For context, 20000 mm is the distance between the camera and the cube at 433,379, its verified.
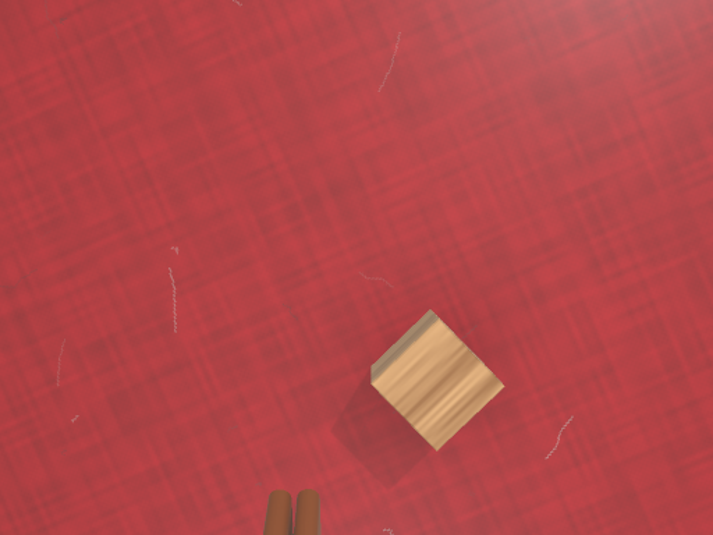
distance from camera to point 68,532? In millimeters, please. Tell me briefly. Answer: It's roughly 270 mm from the lens.
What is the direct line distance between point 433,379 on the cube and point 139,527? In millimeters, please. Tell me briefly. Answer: About 148 mm, straight-line.
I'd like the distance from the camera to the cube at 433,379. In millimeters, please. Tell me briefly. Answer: Roughly 227 mm. The 20000 mm figure must have the wrong number or unit.
